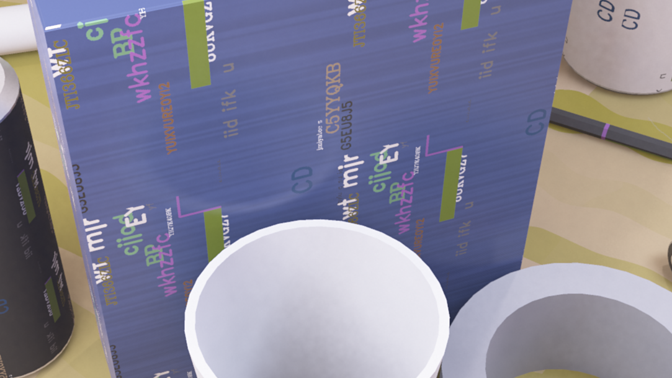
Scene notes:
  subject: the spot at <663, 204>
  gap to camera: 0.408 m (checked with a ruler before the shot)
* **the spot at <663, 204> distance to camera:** 0.408 m.
